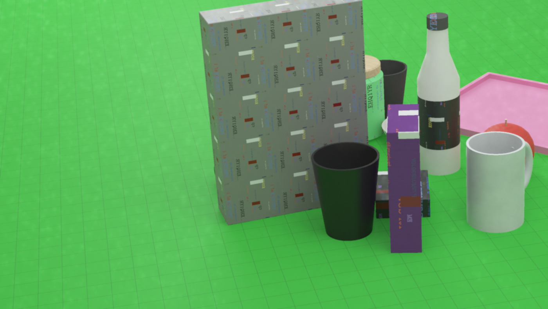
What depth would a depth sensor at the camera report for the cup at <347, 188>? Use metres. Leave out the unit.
1.53
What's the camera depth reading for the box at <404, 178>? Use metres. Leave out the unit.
1.48
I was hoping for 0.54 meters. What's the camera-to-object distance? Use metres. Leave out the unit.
1.48
